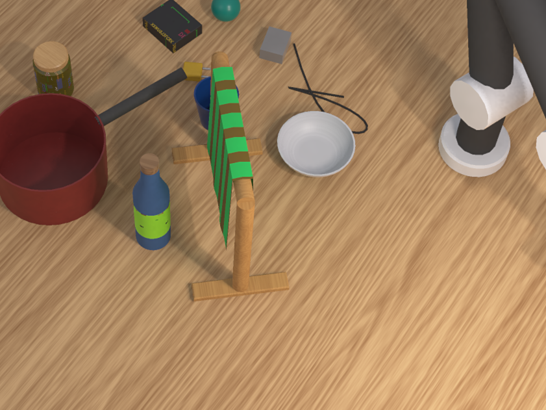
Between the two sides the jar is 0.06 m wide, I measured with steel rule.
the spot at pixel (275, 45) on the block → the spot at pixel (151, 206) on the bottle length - 0.45 m
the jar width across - 0.06 m
